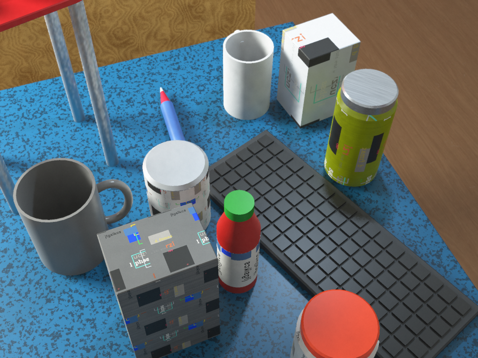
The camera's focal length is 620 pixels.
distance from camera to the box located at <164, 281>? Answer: Estimated at 54.2 cm.
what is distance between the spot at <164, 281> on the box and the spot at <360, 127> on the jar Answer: They're about 30.8 cm apart.
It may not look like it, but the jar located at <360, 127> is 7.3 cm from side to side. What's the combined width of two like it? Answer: Going by the figure you gave, it's 14.6 cm.
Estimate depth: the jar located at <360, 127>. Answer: Depth: 75.7 cm.
